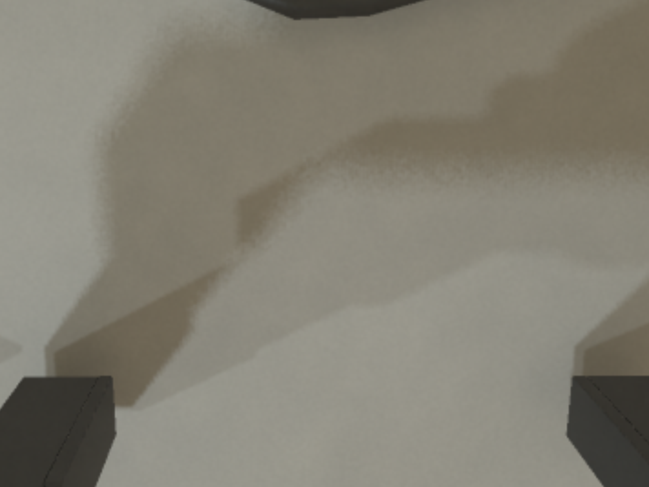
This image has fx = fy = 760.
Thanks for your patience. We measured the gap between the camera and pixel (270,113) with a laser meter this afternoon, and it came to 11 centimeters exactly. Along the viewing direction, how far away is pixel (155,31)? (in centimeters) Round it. approximately 11 centimeters
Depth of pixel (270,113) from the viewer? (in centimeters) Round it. 11 centimeters
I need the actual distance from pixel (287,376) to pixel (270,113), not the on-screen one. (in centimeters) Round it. approximately 4 centimeters
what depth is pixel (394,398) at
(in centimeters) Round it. approximately 12 centimeters
